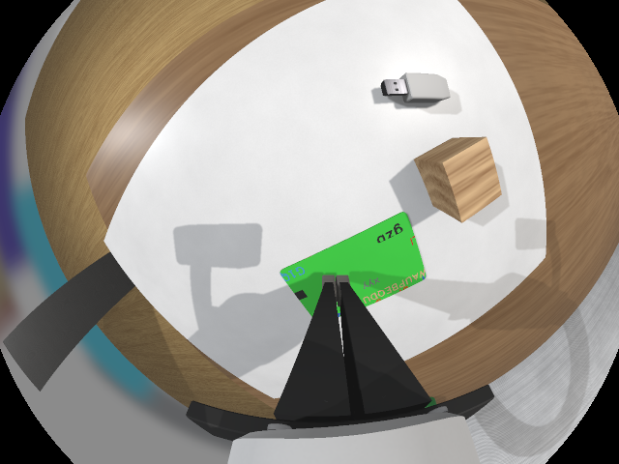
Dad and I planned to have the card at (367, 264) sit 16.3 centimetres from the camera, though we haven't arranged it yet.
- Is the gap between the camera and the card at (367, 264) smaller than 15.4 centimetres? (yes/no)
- Yes
